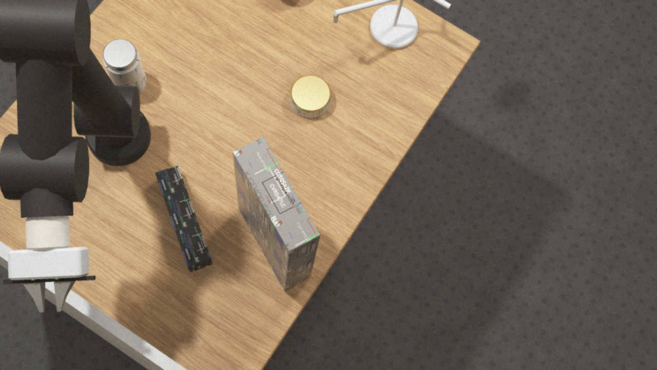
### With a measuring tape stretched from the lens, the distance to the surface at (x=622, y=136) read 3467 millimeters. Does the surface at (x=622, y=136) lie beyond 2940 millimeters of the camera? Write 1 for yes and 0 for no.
1

